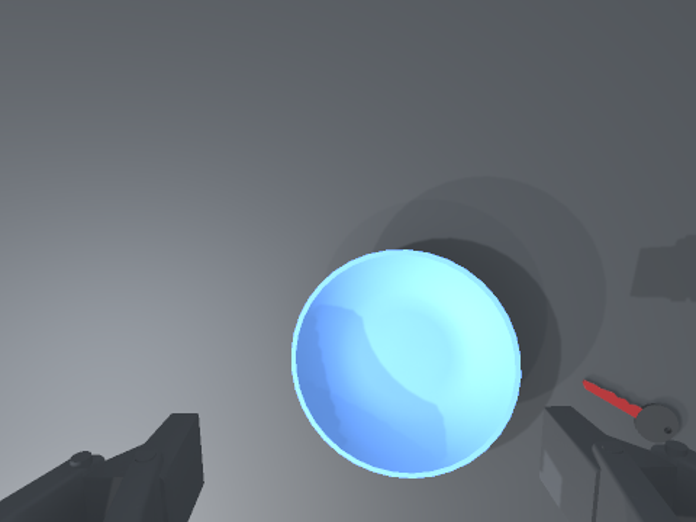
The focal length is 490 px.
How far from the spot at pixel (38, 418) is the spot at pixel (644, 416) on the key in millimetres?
419 mm

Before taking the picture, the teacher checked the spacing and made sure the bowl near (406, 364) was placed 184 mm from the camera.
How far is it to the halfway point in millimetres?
92 mm

